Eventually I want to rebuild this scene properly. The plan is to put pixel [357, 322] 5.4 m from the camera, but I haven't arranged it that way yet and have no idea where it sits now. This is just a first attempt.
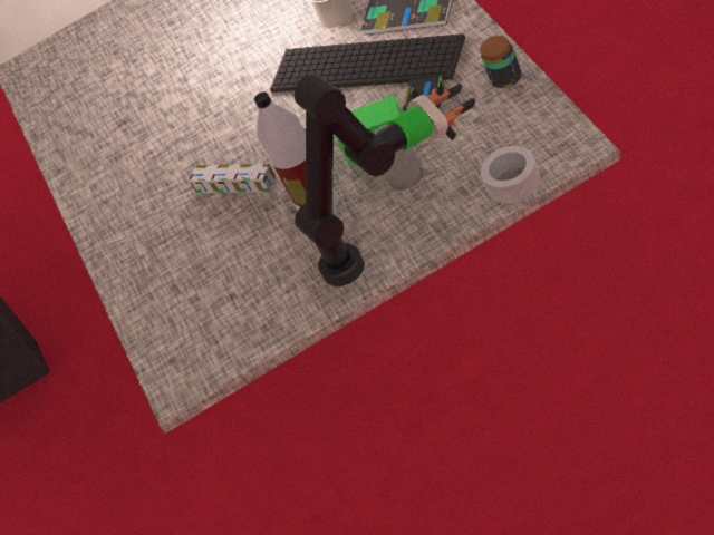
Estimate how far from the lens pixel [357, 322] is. 3.91 m.
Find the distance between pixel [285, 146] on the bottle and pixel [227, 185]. 0.32 m.
